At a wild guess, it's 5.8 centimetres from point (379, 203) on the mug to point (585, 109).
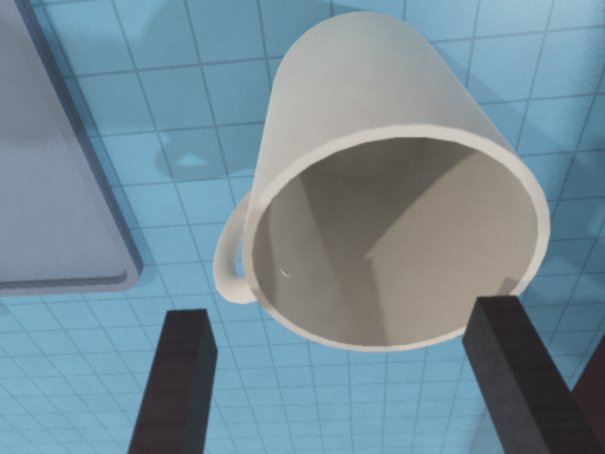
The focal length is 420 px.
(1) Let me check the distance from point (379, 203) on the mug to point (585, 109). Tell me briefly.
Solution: 11.4 centimetres
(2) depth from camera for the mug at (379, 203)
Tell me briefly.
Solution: 20.9 centimetres or so.
